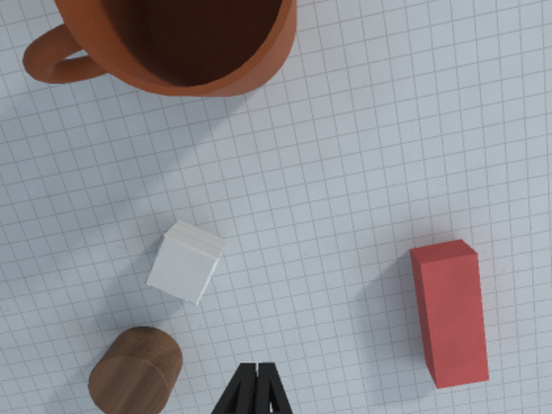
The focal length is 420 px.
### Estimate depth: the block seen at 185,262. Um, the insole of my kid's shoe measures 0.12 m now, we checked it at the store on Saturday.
approximately 0.224 m

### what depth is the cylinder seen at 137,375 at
approximately 0.242 m

